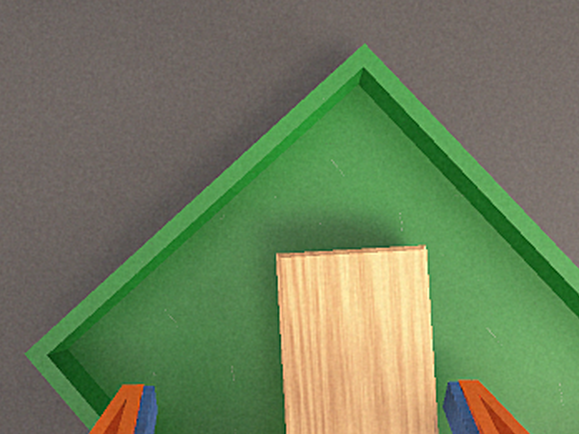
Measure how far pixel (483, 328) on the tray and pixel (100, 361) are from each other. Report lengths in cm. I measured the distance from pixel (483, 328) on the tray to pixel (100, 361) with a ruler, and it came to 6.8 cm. 6.8 cm
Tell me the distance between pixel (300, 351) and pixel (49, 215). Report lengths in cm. 5.5 cm
